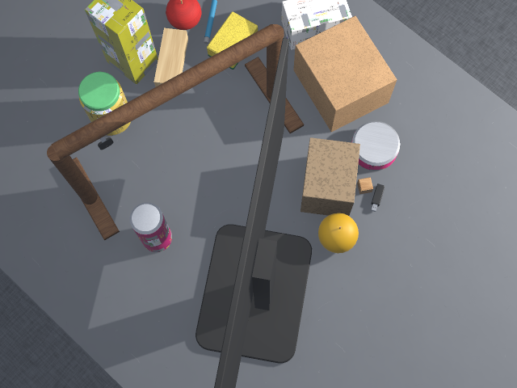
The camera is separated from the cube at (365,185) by 1.36 metres.
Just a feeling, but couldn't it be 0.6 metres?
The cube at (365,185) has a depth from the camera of 1.36 metres.
